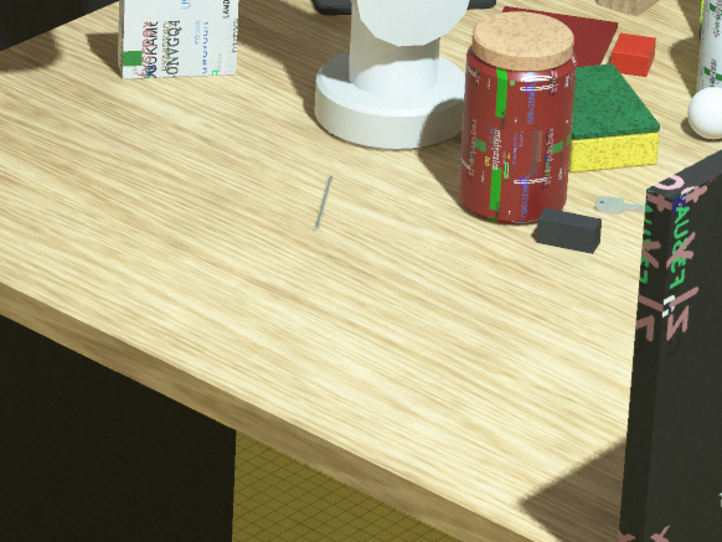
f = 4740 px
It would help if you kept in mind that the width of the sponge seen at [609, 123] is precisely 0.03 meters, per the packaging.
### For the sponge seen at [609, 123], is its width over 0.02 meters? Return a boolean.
true

